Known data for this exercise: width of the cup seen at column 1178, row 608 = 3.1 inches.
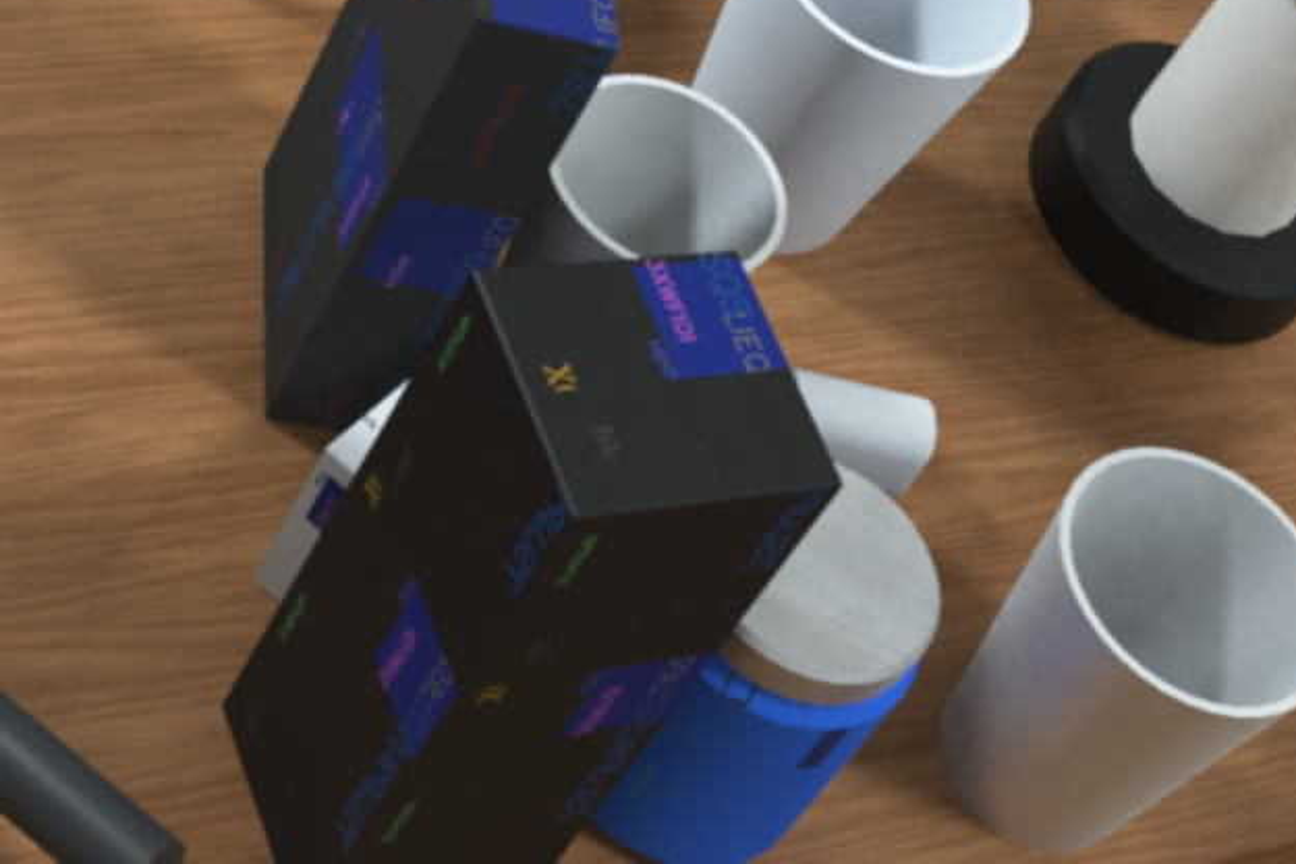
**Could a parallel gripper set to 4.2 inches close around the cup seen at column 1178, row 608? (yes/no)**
Yes

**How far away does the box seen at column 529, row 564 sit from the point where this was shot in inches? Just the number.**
29

